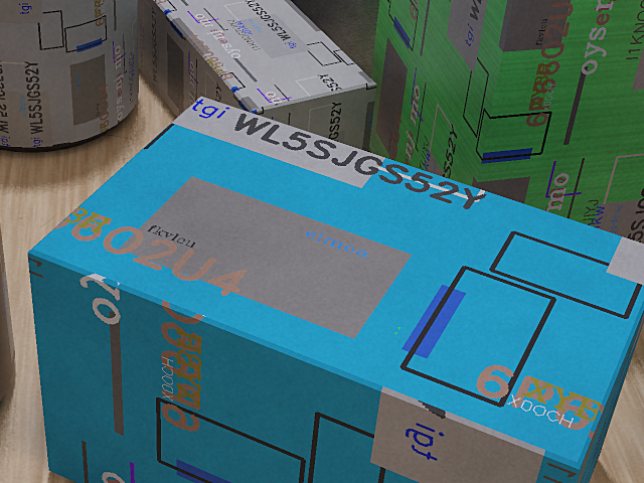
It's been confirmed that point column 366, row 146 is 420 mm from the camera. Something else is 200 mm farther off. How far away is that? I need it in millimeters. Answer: 620 mm
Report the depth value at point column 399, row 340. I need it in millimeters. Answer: 254 mm
